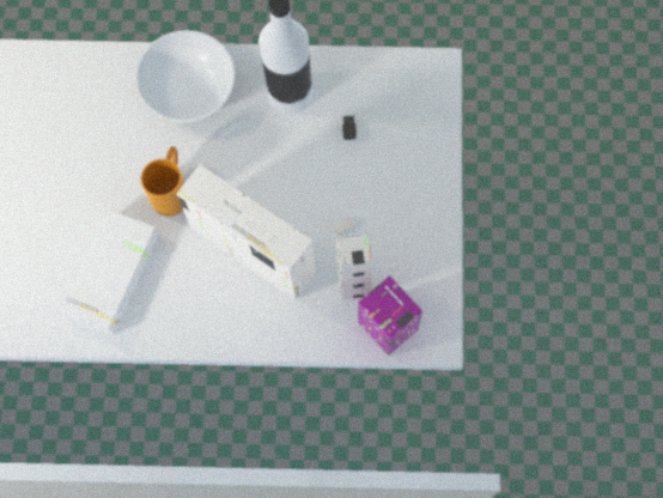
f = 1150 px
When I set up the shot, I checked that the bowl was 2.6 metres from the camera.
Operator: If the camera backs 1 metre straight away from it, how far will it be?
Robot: 3.6 metres.
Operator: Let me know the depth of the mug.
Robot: 2.53 metres.
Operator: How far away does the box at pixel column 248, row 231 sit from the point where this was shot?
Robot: 2.27 metres.
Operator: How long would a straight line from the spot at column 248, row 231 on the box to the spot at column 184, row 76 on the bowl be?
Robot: 0.52 metres.
